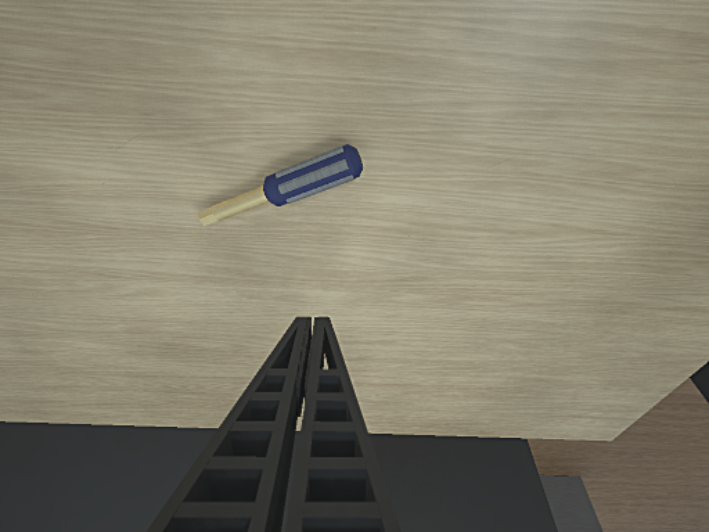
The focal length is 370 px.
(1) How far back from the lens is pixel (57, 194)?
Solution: Seen from the camera, pixel (57, 194) lies at a depth of 20.9 centimeters.
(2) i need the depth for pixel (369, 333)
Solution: Pixel (369, 333) is at a depth of 29.1 centimeters.
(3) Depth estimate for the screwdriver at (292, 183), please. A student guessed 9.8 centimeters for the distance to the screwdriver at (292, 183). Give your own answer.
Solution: Relative to the camera, the screwdriver at (292, 183) sits at a depth of 18.4 centimeters.
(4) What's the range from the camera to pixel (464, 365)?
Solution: Along the camera's viewing axis, pixel (464, 365) is 31.9 centimeters out.
